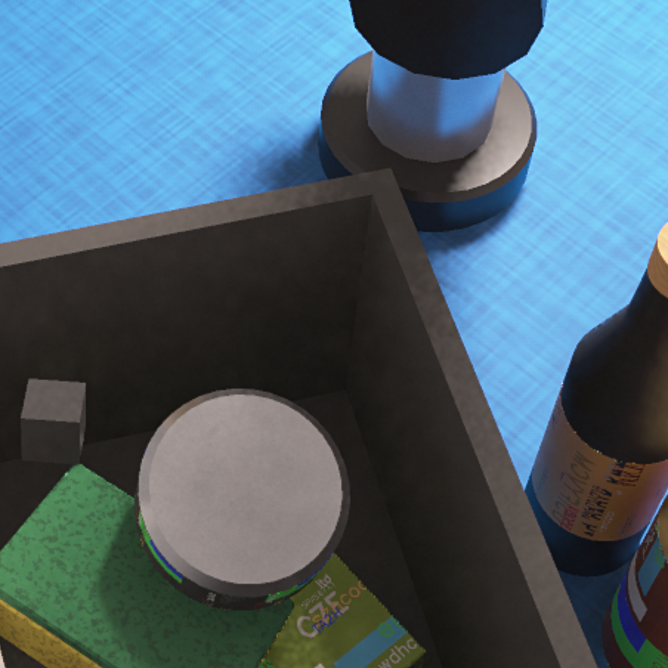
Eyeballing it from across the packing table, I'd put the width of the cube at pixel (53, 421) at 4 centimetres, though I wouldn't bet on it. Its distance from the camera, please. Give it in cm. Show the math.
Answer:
True size ≈ 2.7 cm
Endpoints: (21, 419), (84, 423)
Size in pixels = √((84 - 21)² + (423 - 419)²) = 63 px
Focal length ≈ 1500 px
Distance from the camera = focal length · true size / size in pixels = 1500 · 2.7 / 63 = 64.3 cm
